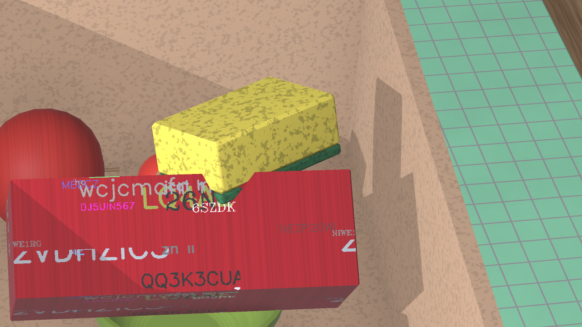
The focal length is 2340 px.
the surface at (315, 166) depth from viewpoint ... 1.61 m
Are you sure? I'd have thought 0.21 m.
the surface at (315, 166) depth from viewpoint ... 1.61 m
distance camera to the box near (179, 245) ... 1.35 m
